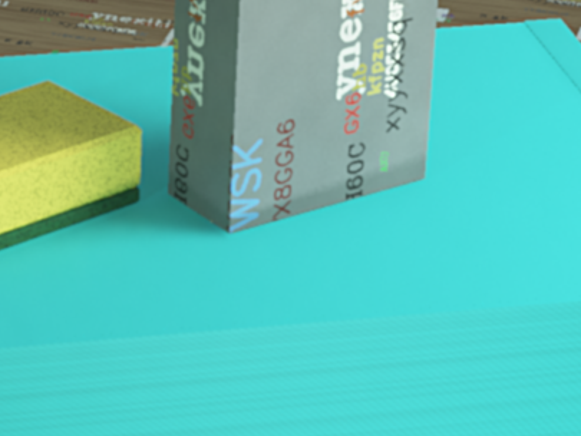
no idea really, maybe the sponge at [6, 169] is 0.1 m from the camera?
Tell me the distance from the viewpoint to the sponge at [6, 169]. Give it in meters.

~1.34 m.

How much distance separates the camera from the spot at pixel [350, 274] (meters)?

~1.35 m.

